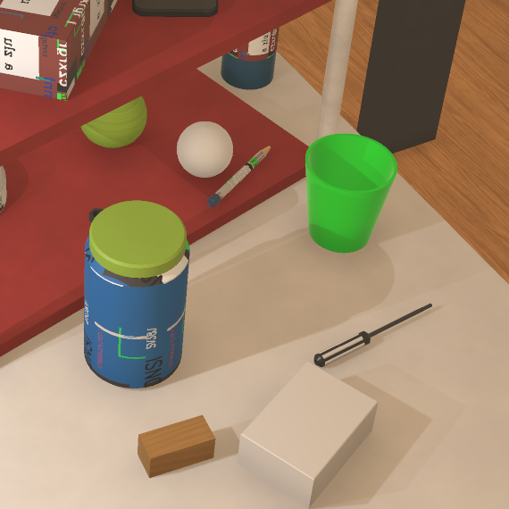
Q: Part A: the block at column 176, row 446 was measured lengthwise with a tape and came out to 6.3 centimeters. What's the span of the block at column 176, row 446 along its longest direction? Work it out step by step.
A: True span = 6.3 cm (as stated)
Answer: 6.3 cm
